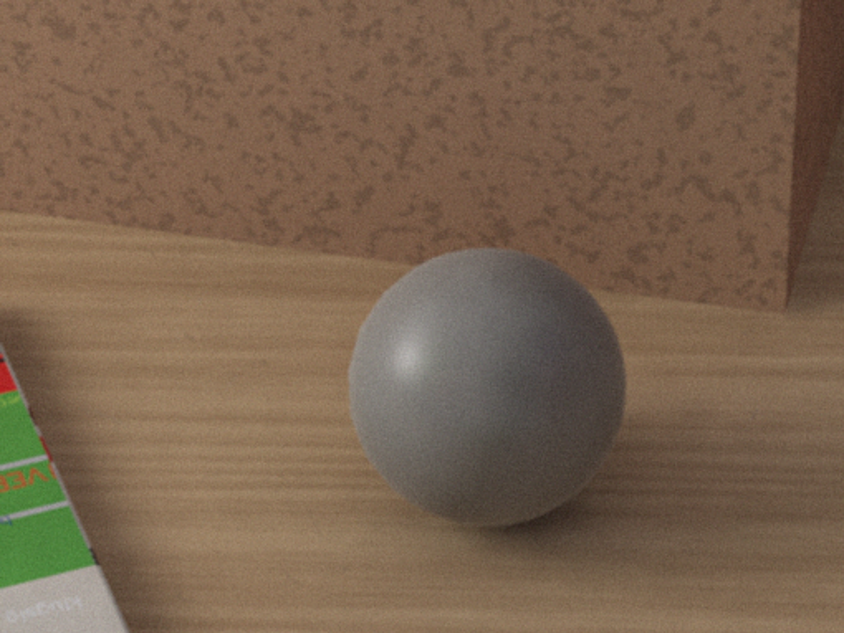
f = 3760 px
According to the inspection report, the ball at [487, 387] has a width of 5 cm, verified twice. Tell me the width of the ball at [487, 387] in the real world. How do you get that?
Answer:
Real size = 5.0 cm (given)
There's nothing to calculate: the width is 5.0 cm.
